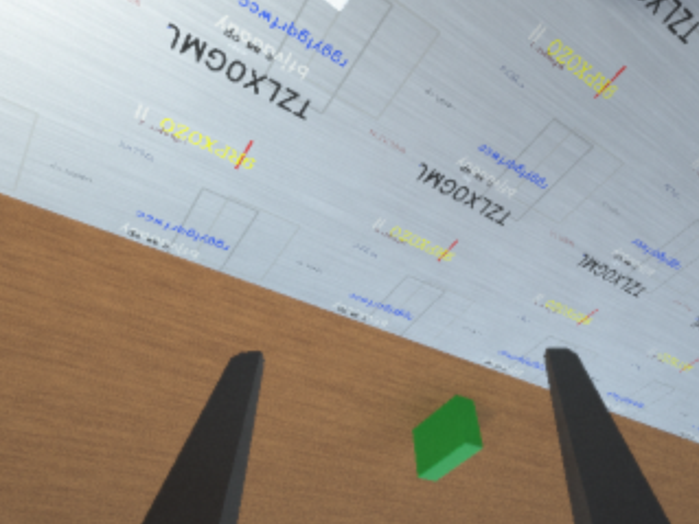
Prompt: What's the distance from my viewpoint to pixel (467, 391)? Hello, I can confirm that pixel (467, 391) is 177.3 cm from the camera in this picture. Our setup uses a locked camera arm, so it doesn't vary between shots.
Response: 177.3 cm

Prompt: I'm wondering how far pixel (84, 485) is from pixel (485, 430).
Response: 145.8 cm

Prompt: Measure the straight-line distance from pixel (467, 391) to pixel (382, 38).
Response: 166.9 cm

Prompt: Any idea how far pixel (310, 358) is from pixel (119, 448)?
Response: 78.9 cm

